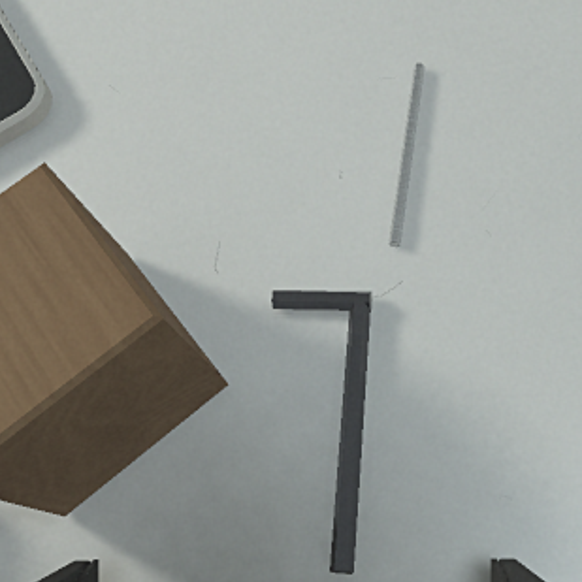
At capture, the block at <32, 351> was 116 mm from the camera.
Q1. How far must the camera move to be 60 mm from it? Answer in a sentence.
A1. That would be 56 mm.

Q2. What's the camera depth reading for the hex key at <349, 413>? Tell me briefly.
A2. 137 mm from the camera.

